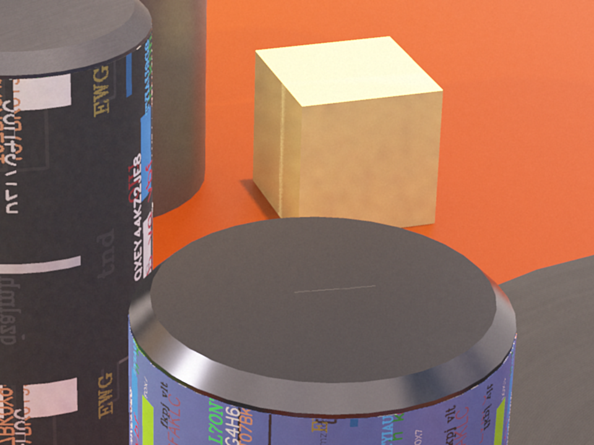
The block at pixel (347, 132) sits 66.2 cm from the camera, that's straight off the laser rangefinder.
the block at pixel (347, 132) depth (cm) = 66.2
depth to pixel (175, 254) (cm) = 42.6
